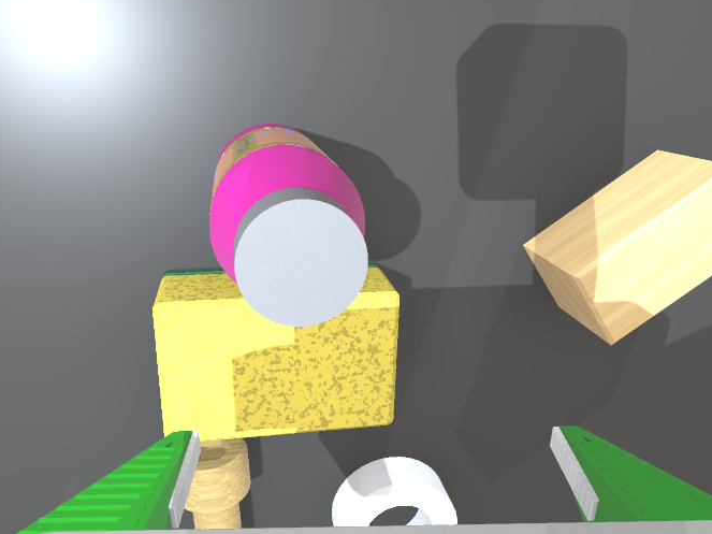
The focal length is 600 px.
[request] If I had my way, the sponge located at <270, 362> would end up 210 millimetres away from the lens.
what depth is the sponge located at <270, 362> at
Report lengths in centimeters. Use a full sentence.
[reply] The z-distance from the camera to the sponge located at <270, 362> is 21.5 centimeters.
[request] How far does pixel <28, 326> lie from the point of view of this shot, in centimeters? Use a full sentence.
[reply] In camera coordinates, pixel <28, 326> has a depth of 23.1 centimeters.
